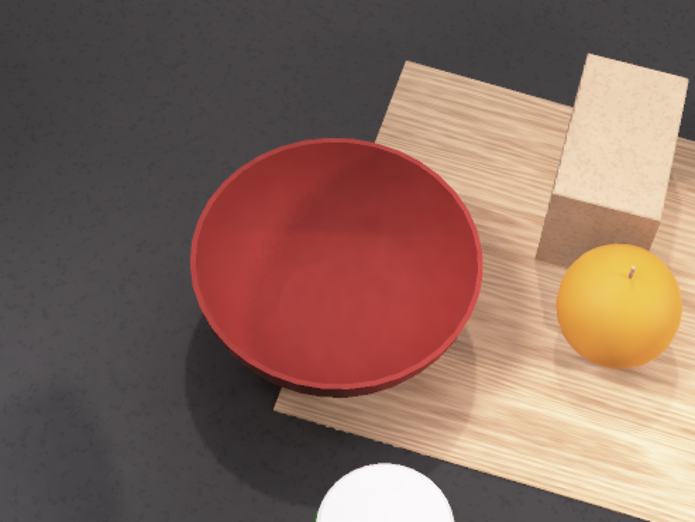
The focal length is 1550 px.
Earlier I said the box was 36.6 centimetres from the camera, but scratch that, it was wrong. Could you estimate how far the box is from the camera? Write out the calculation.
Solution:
Real span ≈ 11.6 cm
Opposite edges: (595, 247), (641, 66)
Span in pixels = √((641 − 595)² + (247 − 66)²) = 187 px
Distance = focal length × real span / span in pixels = 1550 × 11.6 / 187 = 96.1 cm
